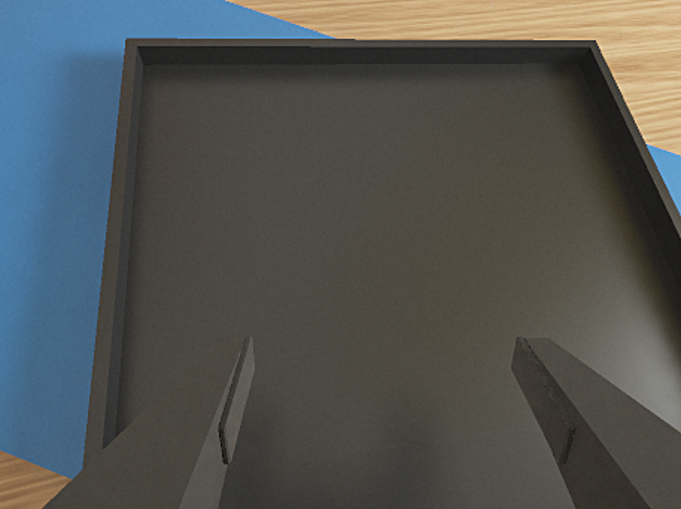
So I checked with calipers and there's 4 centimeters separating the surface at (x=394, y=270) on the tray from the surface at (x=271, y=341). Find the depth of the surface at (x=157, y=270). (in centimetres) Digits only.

12.8

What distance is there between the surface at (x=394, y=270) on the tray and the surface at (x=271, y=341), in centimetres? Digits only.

4

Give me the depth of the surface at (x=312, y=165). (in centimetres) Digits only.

14.8

